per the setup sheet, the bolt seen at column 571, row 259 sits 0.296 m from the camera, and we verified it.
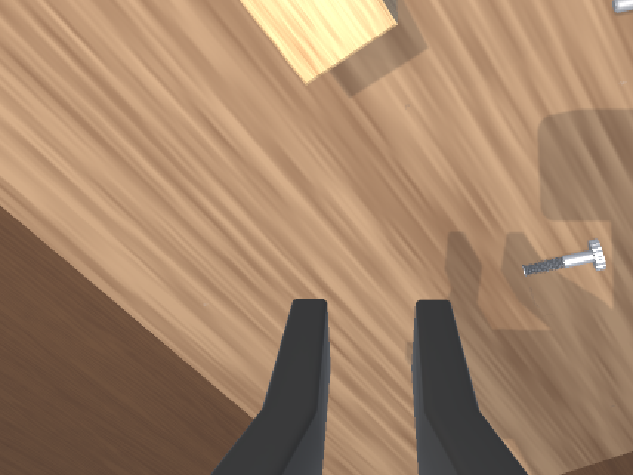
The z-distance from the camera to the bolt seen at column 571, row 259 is 0.296 m.
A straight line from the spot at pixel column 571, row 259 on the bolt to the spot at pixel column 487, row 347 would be 0.083 m long.
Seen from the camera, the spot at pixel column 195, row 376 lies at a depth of 2.002 m.
